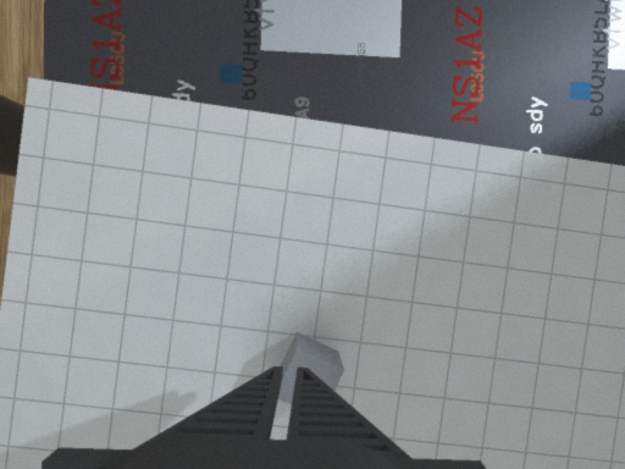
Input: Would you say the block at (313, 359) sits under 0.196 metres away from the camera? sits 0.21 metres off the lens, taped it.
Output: no
